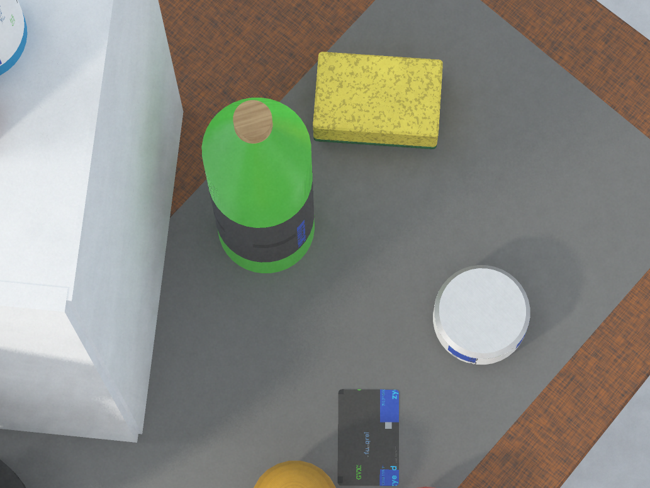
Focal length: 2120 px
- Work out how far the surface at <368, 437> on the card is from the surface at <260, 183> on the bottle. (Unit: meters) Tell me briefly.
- About 0.31 meters apart.
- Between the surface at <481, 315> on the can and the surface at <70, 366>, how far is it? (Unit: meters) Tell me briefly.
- It comes to 0.45 meters.
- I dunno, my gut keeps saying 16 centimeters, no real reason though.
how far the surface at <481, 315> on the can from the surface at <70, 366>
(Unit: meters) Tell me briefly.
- Approximately 0.45 meters.
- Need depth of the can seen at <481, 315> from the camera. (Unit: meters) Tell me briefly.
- Maybe 1.87 meters.
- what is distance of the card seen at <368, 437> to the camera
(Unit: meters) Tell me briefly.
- 1.87 meters.
